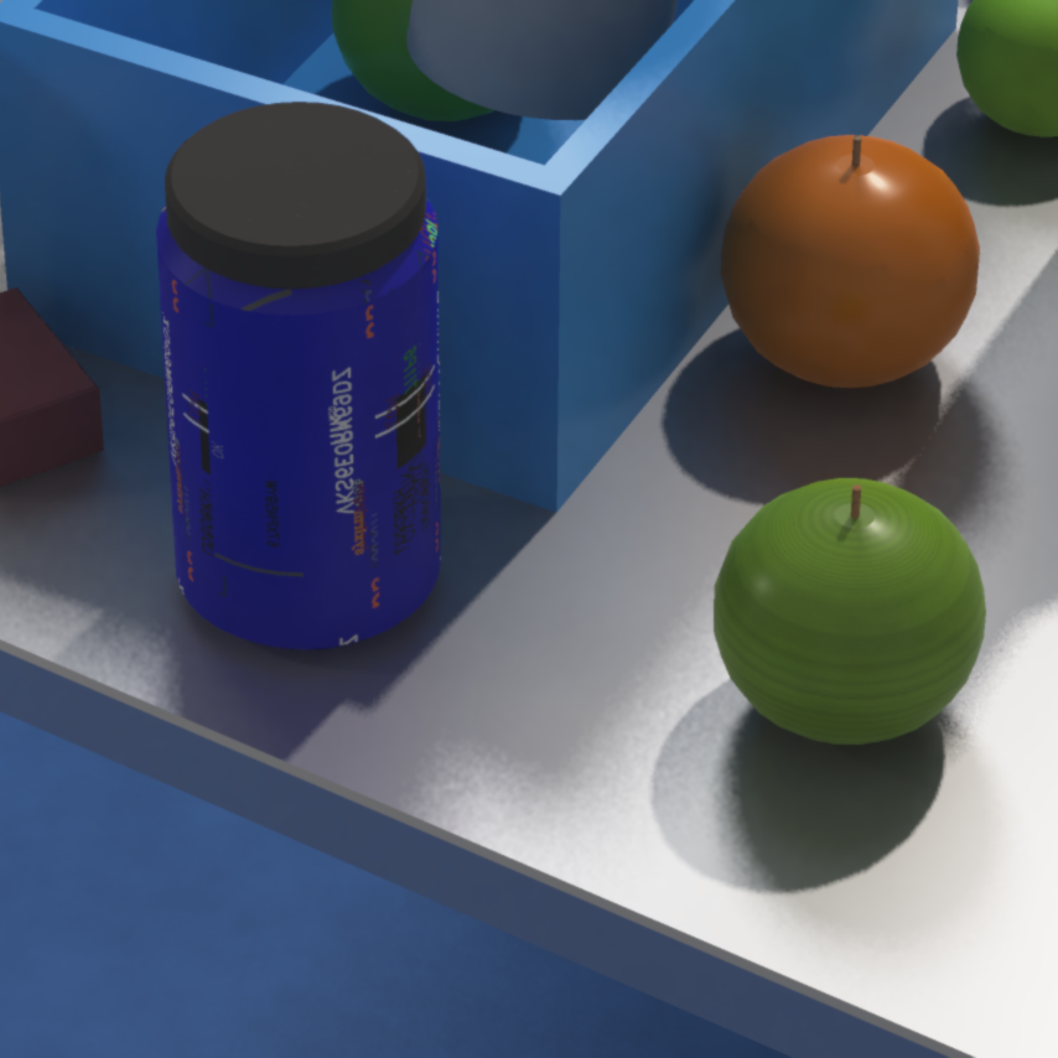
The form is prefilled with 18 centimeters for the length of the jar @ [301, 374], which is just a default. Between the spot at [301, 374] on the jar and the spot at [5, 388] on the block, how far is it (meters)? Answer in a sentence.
Between the spot at [5, 388] on the block and the spot at [301, 374] on the jar, the distance is 0.16 m.
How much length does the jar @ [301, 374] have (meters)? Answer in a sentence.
The true length of the jar @ [301, 374], not its pixel size, is 0.16 m.
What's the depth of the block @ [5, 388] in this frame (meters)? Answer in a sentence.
The camera is separated from the block @ [5, 388] by 1.44 m.
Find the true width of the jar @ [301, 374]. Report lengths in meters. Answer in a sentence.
Measured across, the jar @ [301, 374] comes to 0.08 m.
